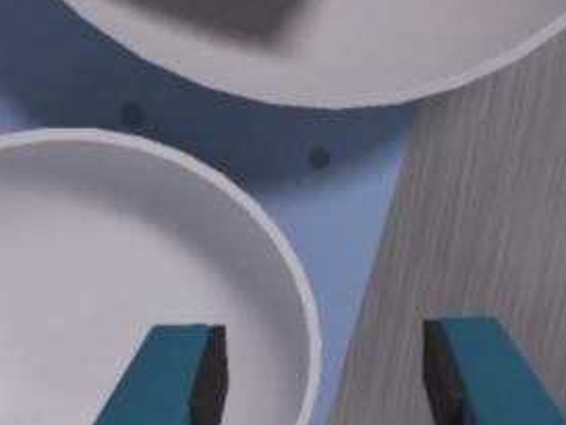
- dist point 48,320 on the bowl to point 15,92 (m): 0.07
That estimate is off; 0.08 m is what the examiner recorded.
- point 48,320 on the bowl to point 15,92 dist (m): 0.08
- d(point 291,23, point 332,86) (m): 0.03
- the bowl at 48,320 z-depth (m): 0.25
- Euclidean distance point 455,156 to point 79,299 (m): 0.14
